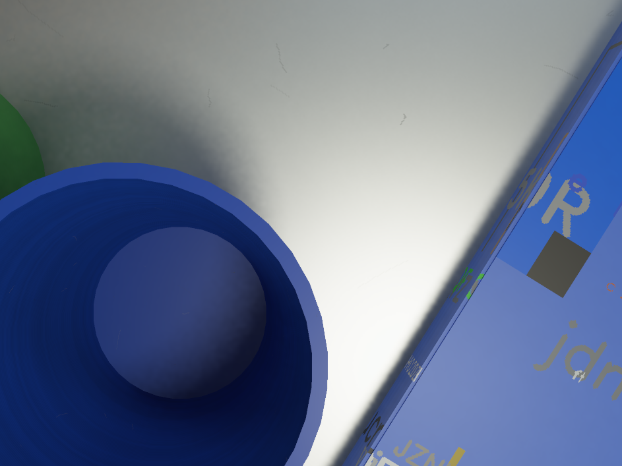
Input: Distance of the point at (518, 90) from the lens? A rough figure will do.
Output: The depth is 0.25 m.
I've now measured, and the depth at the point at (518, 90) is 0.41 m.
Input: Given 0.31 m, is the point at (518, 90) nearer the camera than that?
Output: no
